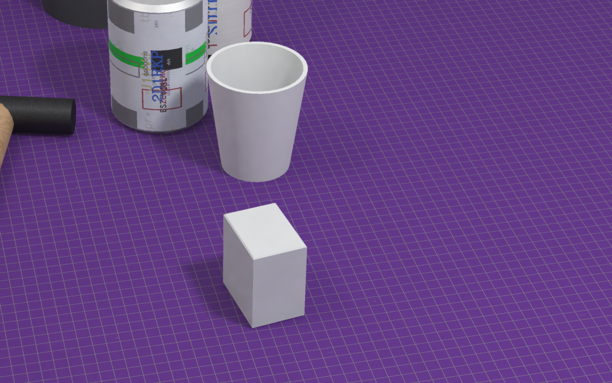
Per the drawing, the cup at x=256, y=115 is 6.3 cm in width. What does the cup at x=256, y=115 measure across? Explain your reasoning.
Physical span = 6.3 cm (as stated)
Answer: 6.3 cm
